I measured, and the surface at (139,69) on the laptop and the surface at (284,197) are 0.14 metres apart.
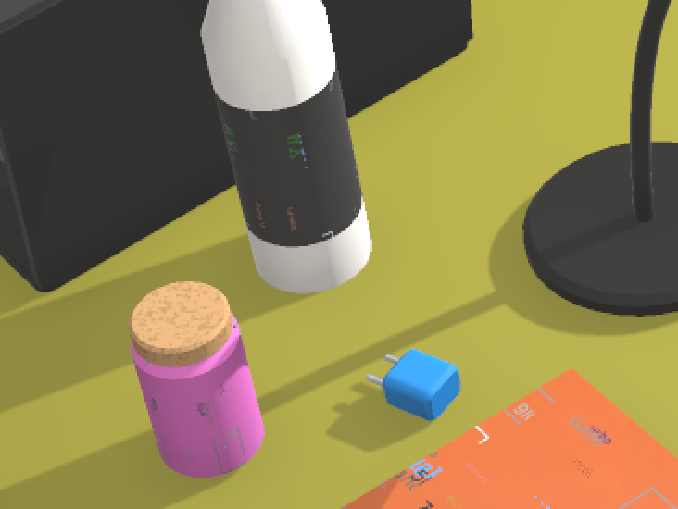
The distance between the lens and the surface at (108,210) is 1.98 metres.
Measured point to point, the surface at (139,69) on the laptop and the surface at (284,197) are 0.14 metres apart.
